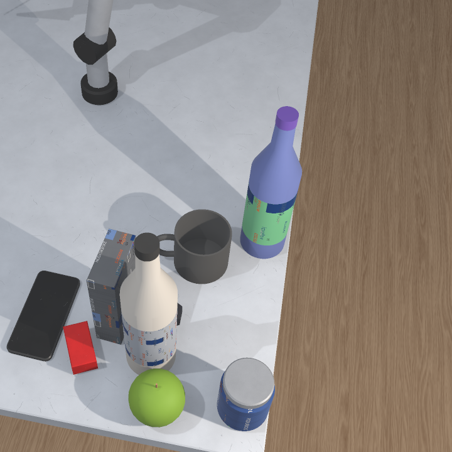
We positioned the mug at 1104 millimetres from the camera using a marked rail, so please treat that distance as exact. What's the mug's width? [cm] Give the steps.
Distance ≈ 110.4 cm (as stated)
Edge pixels: (175, 267), (229, 224)
Span in the image = √((229 − 175)² + (267 − 224)²) = 69 px
Focal length ≈ 680 px
Actual span = distance × span in the image / focal length = 110.4 × 69 / 680 = 11.2 cm
